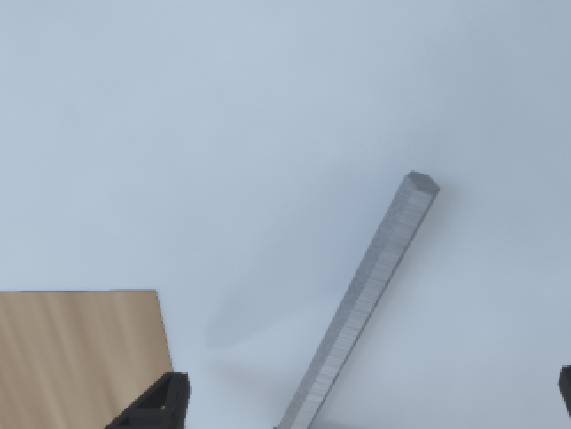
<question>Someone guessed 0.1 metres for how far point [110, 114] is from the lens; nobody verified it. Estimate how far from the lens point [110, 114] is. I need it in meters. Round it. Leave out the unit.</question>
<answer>0.11</answer>
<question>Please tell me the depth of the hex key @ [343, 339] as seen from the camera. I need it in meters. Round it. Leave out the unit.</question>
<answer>0.13</answer>
